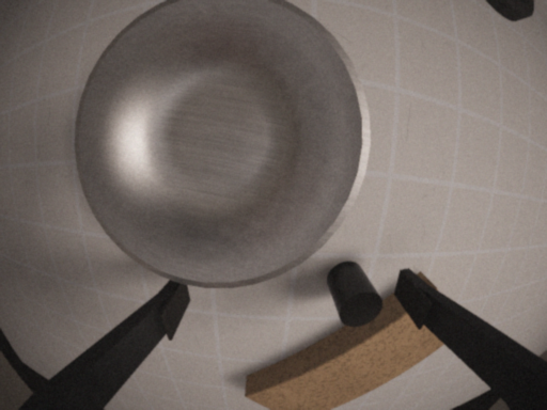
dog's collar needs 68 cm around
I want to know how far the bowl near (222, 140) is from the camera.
11 cm.

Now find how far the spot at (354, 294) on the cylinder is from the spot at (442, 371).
22 cm.

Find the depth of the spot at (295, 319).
14 cm.

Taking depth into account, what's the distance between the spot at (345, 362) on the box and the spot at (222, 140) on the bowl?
15 cm.

